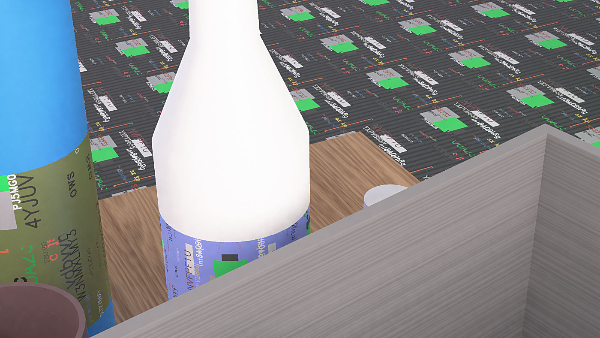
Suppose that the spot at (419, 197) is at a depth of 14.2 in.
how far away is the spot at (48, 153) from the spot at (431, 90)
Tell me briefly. I get 58.1 in.
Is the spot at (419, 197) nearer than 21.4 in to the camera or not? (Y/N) Y
